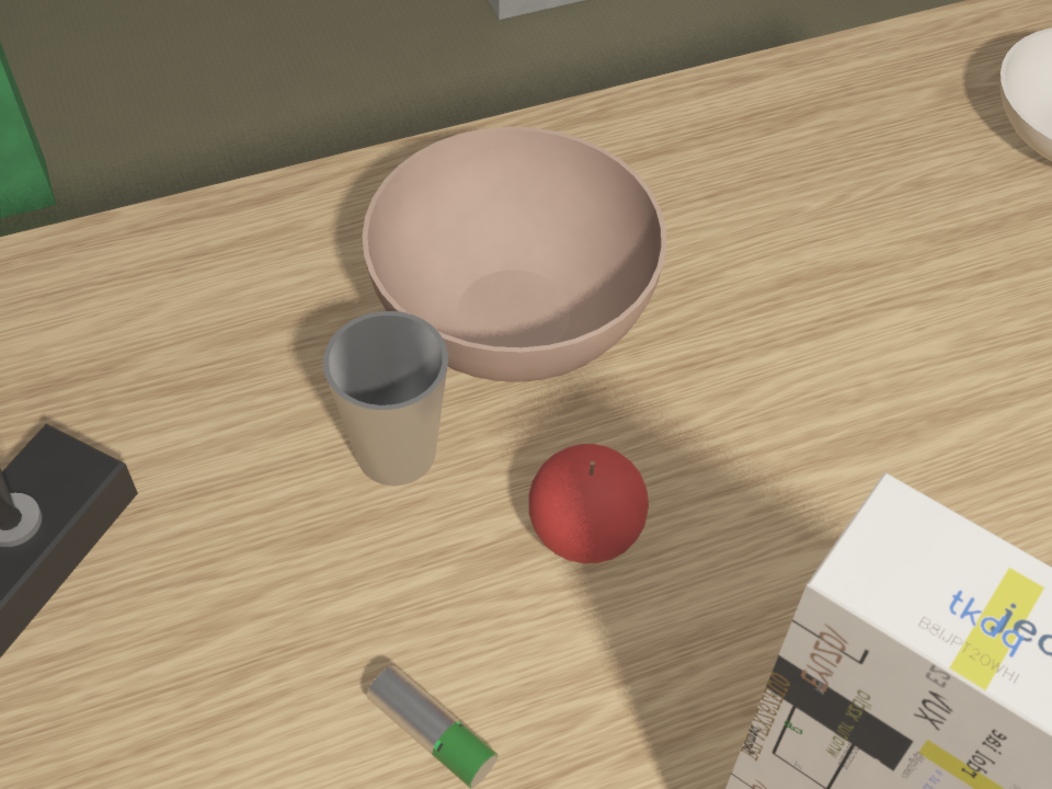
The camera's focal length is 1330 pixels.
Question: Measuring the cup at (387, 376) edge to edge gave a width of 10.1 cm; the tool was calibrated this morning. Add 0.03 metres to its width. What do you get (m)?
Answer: 0.131

